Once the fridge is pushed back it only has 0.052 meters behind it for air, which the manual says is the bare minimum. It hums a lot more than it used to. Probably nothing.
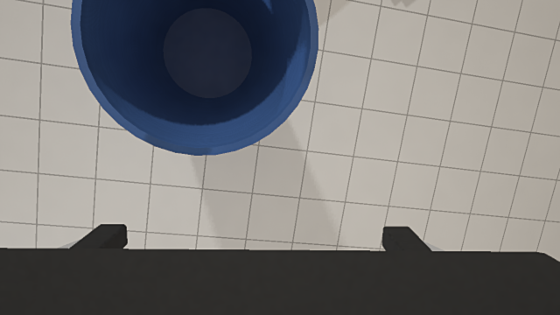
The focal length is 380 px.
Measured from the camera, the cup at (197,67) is 0.239 meters away.
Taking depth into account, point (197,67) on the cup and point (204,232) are 0.111 meters apart.
